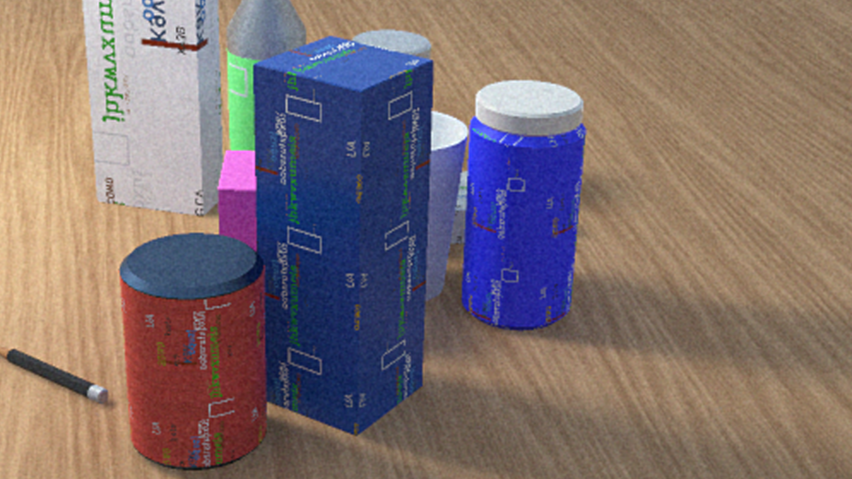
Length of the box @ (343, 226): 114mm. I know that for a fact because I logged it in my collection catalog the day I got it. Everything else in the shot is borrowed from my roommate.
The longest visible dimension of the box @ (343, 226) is 114mm.
